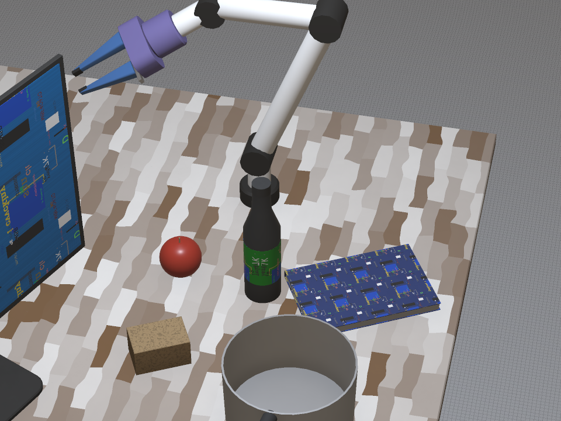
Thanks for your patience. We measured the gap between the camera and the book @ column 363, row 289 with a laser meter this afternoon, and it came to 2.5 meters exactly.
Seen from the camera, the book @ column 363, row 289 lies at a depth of 2.5 meters.
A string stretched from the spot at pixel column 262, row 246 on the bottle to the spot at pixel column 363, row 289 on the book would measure 0.2 meters.
